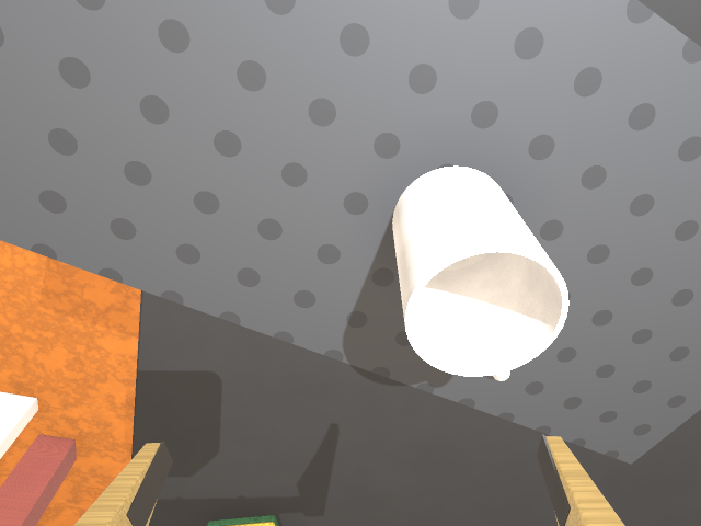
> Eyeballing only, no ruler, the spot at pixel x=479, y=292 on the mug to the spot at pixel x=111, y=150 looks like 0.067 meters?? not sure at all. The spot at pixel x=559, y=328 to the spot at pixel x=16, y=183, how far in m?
Looks like 0.313 meters.
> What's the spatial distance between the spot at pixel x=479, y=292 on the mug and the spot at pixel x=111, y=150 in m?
Estimated: 0.231 meters.
